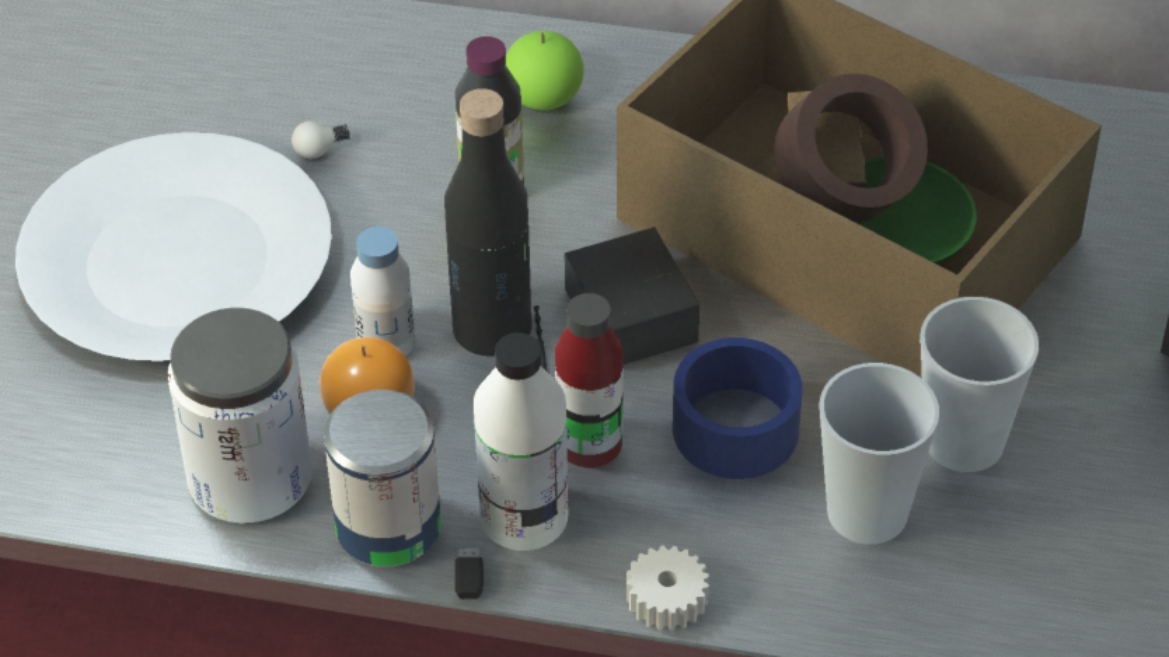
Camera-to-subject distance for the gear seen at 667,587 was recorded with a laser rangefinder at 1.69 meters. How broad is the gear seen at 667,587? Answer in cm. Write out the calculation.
Depth ~ 169.0 cm (from the question)
Edges: (627, 587), (708, 587)
Size in the image = 708 - 627 = 81 px
Focal length ~ 2580 px
True size = depth * size in the image / focal length = 169.0 * 81 / 2580 = 5.3 cm
